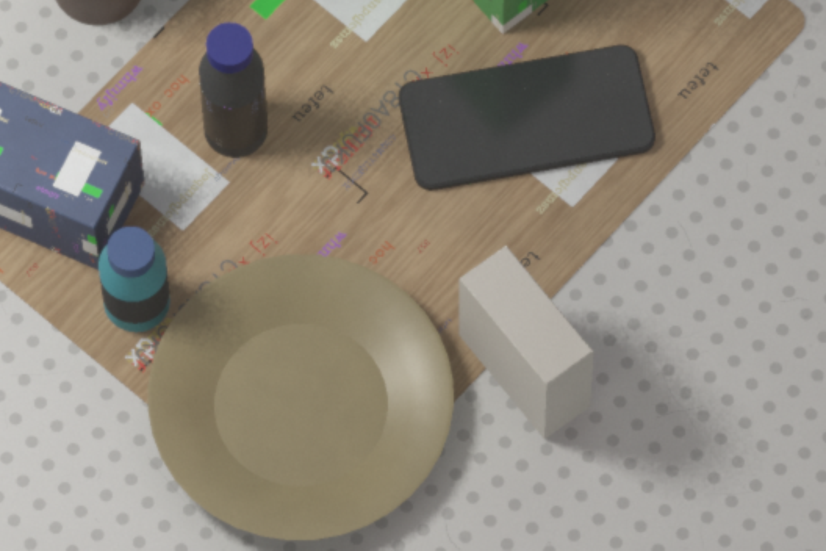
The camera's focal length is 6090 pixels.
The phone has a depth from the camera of 4 metres.
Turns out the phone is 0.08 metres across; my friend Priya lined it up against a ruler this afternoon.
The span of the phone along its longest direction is 0.17 metres.
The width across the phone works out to 0.08 metres.
